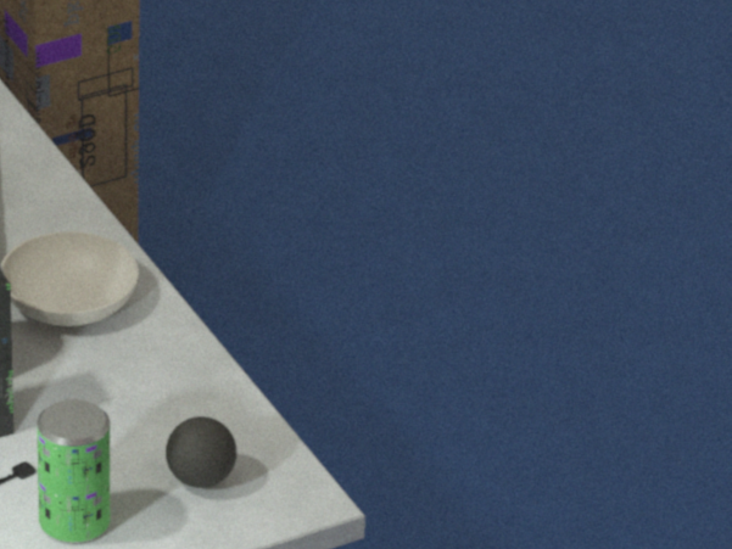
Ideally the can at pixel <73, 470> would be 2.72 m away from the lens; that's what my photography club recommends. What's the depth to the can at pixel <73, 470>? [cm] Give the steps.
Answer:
Real span ~ 13.3 cm
Edges: (73, 399), (73, 542)
Apparent span = 542 - 399 = 143 px
Focal length ~ 3690 px
Depth = focal length * real span / apparent span = 3690 * 13.3 / 143 = 343.2 cm
